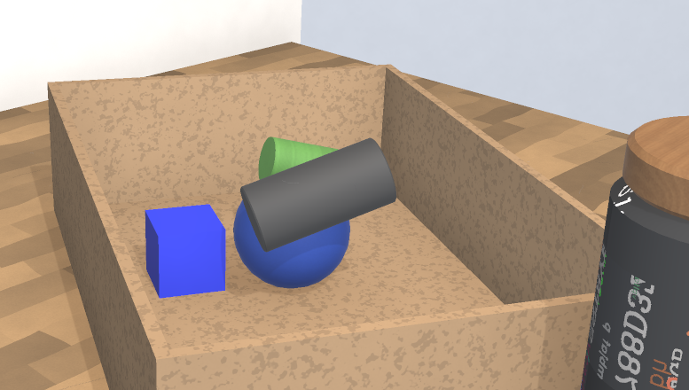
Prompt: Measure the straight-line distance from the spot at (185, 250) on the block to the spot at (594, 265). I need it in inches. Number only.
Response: 7.5

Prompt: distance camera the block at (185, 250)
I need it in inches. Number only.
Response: 21.1

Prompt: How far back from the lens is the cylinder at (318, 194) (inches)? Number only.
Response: 19.6

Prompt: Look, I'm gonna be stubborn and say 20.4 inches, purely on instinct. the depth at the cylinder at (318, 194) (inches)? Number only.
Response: 19.6

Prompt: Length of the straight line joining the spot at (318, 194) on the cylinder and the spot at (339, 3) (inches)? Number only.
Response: 104.7

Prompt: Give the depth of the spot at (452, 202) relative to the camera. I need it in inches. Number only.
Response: 23.6

